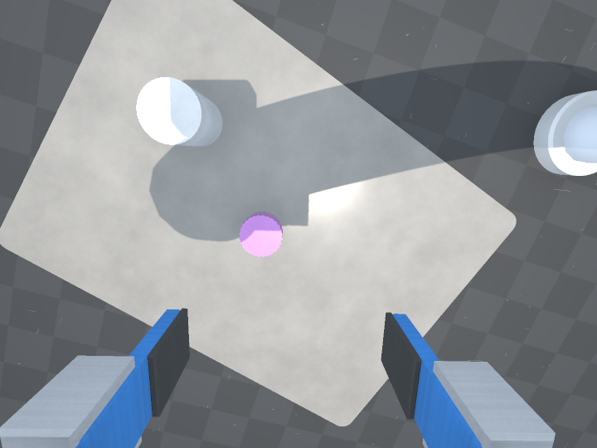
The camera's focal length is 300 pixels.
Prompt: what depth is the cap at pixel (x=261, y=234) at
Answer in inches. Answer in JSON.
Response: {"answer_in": 13.3}

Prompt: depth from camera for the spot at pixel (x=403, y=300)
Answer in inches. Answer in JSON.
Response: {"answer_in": 15.3}

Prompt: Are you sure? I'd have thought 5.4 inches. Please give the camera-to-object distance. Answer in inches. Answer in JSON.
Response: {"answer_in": 15.3}

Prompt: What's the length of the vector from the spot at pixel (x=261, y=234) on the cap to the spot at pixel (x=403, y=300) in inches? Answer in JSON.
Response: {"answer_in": 8}

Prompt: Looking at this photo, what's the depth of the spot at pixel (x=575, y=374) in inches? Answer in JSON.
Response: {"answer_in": 16.9}

